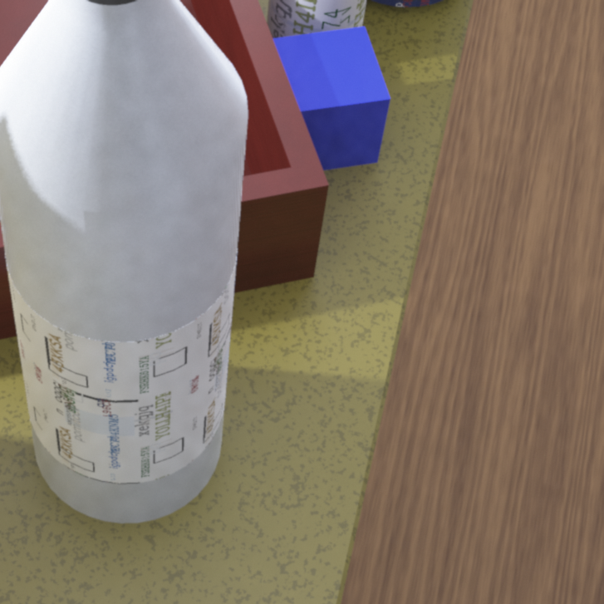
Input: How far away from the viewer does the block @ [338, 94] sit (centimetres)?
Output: The camera sees the block @ [338, 94] at a depth of 73.3 centimetres.
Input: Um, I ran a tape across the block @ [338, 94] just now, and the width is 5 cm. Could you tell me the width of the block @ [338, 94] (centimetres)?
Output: For the block @ [338, 94], the width is 5 centimetres.
